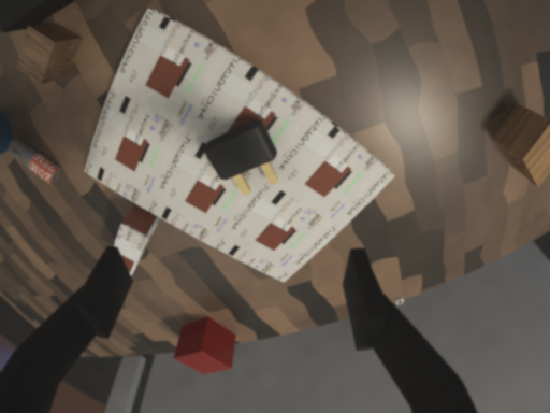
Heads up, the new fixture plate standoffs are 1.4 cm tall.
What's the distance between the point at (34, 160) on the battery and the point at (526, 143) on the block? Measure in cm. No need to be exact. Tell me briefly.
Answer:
Around 43 cm.
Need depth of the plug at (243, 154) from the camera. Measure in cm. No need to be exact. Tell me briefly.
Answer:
18 cm.
